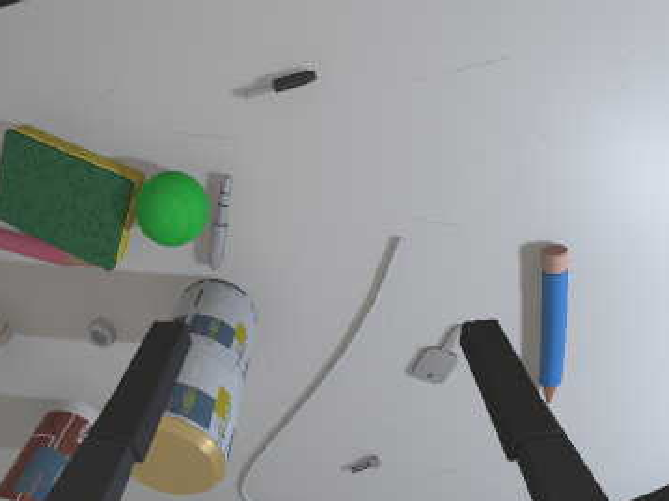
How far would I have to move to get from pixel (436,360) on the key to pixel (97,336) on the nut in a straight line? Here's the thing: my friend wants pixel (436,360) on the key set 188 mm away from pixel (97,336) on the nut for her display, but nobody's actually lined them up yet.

243 mm

